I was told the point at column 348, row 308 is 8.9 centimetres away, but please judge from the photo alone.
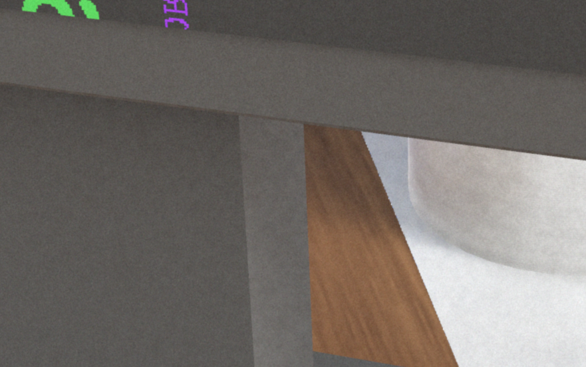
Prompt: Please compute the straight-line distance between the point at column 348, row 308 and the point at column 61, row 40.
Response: 16.8 centimetres

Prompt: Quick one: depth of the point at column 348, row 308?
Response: 37.4 centimetres

